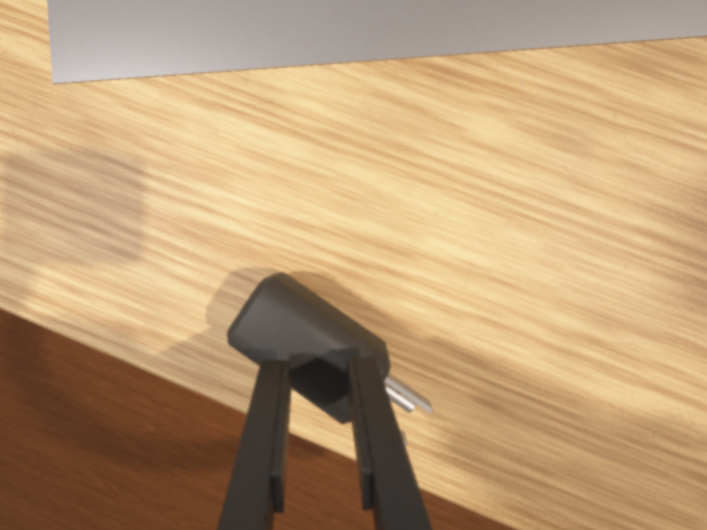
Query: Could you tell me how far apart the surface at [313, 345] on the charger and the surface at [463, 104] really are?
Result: 3.6 in
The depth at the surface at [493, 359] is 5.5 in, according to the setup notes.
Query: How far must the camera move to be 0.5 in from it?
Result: 5 in
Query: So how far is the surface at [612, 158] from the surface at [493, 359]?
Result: 3 in
